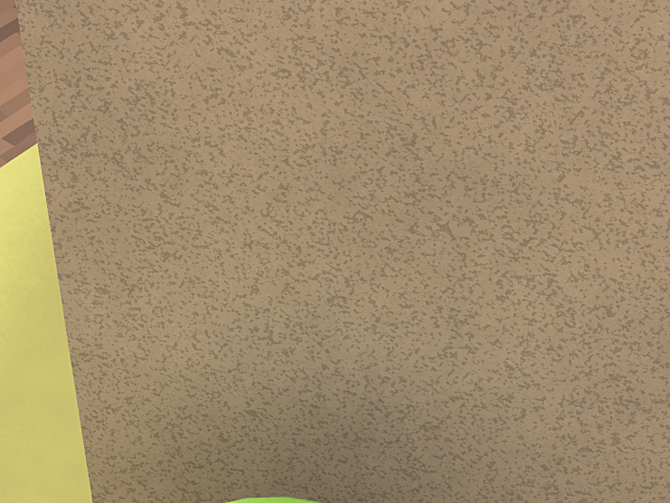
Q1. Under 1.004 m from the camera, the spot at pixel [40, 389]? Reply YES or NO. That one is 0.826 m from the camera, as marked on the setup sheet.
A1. YES

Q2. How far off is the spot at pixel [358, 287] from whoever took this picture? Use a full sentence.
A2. The spot at pixel [358, 287] sits 0.678 m from the camera.

